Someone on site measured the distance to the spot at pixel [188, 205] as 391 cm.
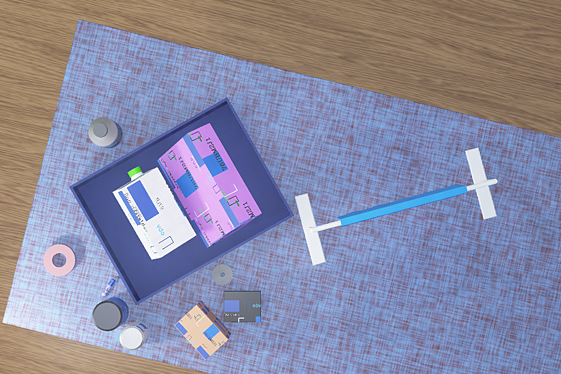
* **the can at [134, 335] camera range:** 382 cm
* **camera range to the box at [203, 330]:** 379 cm
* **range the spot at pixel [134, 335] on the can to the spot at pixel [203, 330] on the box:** 20 cm
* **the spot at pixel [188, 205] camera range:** 391 cm
